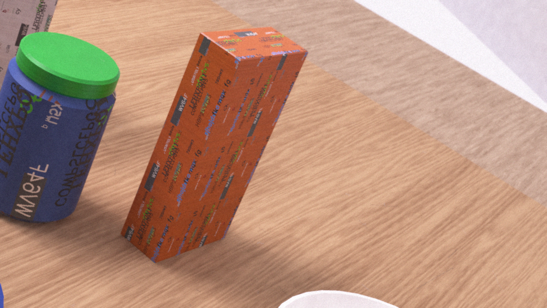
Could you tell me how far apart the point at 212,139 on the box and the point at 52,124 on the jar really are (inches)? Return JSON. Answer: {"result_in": 4.3}
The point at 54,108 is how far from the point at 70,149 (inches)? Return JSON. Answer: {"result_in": 1.4}
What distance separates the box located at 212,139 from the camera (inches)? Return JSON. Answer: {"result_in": 27.7}
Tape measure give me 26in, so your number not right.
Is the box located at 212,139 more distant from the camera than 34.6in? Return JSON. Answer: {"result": false}
